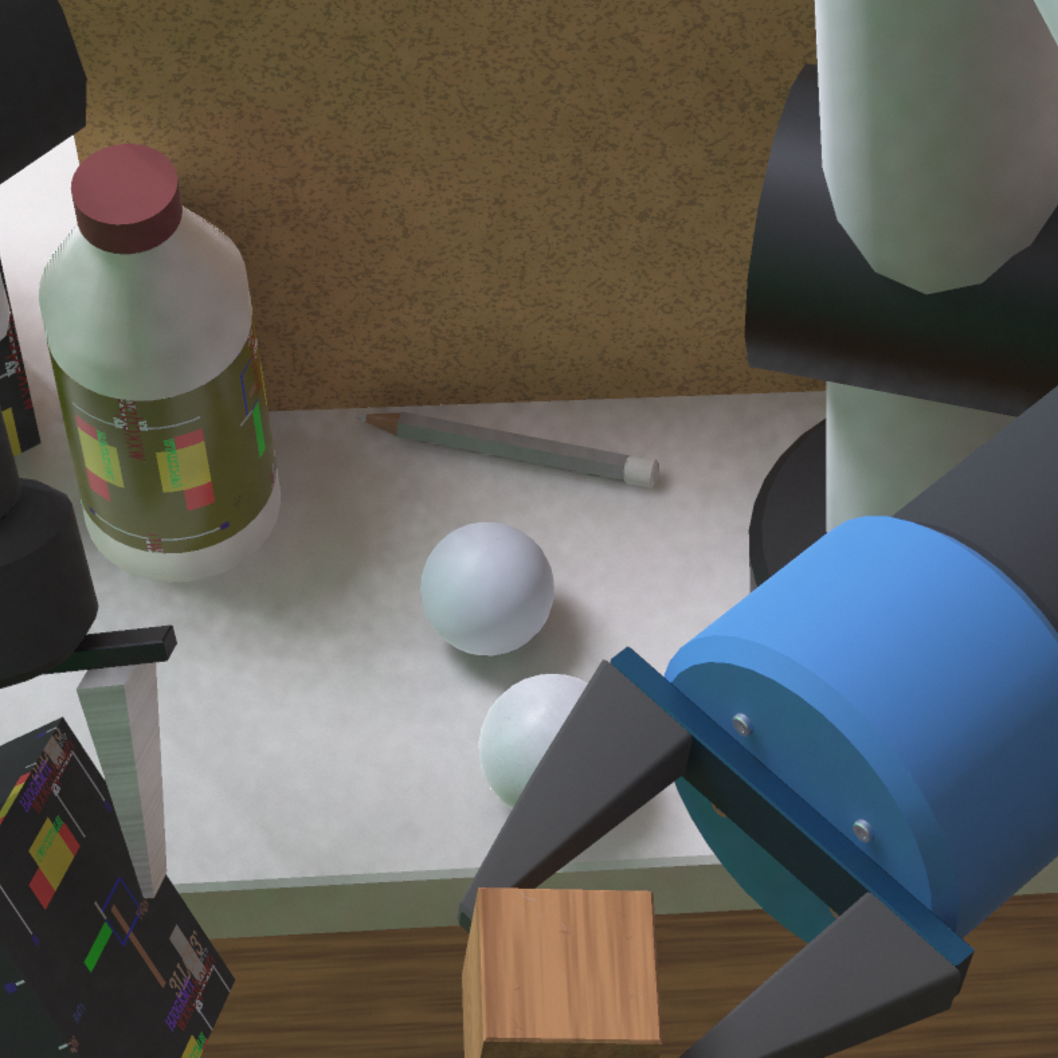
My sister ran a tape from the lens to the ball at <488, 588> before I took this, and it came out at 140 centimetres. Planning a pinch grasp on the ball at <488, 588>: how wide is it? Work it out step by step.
Depth = 140.0 cm, as given
Edge pixels: (420, 588), (553, 588)
Apparent span = 553 - 420 = 133 px
Focal length ≈ 4750 px
True span = depth · apparent span / focal length = 140.0 · 133 / 4750 = 3.9 cm
